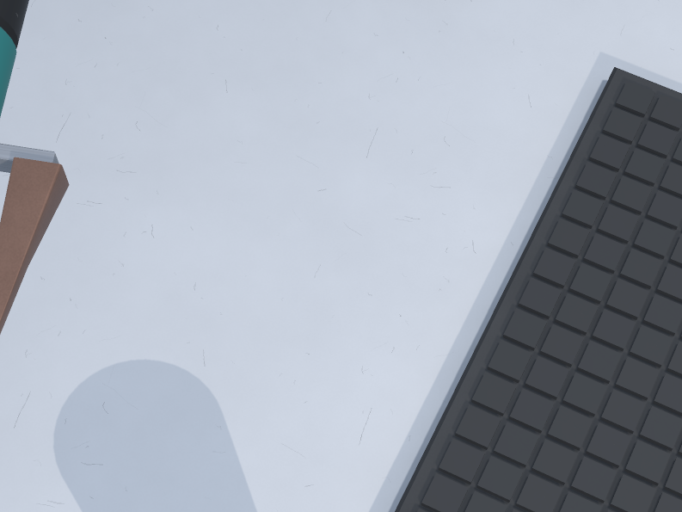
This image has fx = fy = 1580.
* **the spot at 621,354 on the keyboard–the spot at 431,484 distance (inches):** 4.5
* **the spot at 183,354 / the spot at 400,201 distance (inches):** 5.5
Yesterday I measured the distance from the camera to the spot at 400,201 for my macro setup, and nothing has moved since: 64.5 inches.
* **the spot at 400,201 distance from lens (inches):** 64.5
